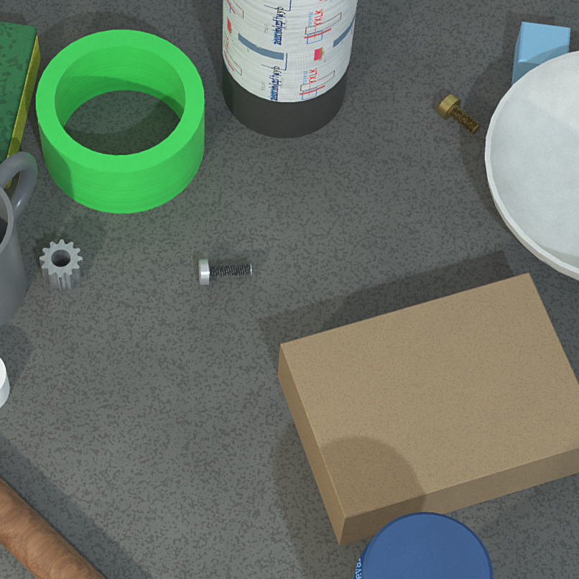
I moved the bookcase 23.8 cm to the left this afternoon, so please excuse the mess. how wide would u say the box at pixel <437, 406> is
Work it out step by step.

Distance from the camera ≈ 95.9 cm
Endpoints: (303, 446), (570, 365)
Span in the image = √((570 − 303)² + (446 − 365)²) = 279 px
Focal length ≈ 1770 px
Real span = distance from the camera × span in the image / focal length = 95.9 × 279 / 1770 = 15.1 cm
